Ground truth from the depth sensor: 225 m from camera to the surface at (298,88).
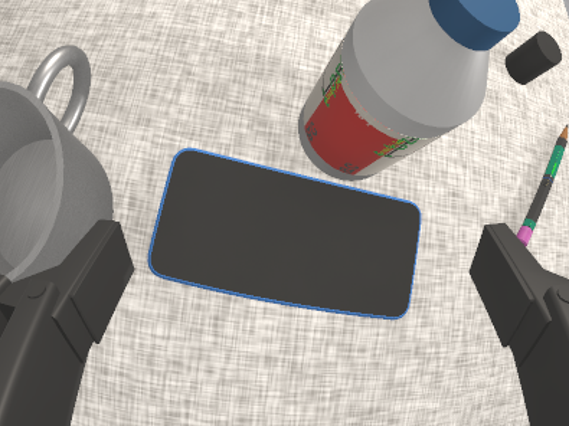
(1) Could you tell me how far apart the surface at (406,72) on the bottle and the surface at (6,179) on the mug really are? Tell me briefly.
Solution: Roughly 219 mm.
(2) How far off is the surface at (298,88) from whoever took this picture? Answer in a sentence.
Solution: Roughly 225 mm. The 225 m figure must have the wrong number or unit.
